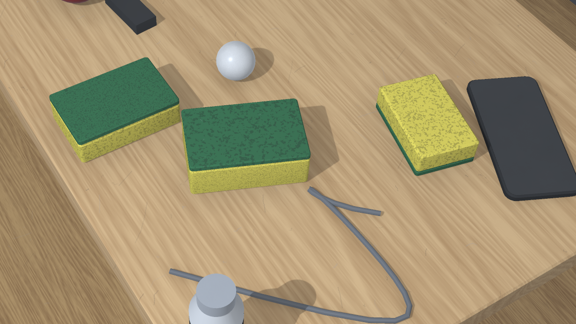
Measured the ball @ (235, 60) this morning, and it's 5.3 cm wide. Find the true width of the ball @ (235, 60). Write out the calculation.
True span = 5.3 cm, as given
So the width is 5.3 cm.
